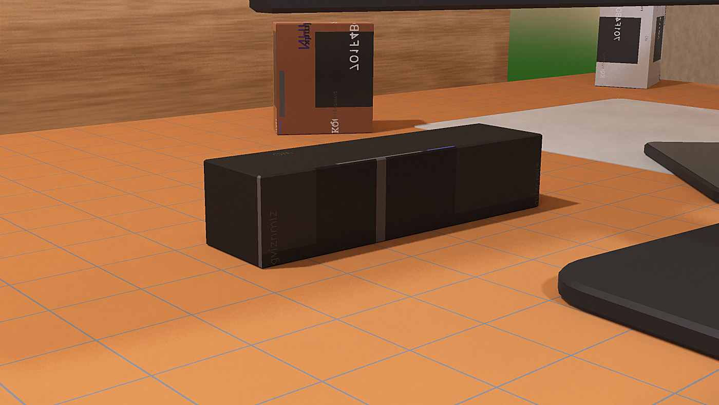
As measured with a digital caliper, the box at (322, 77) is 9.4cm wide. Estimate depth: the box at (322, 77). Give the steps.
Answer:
True span ~ 9.4 cm (as stated)
Opposite edges: (273, 78), (373, 78)
Span in the image = 373 - 273 = 100 px
Focal length ~ 930 px
Distance from the camera = focal length * true span / span in the image = 930 * 9.4 / 100 = 87.4 cm
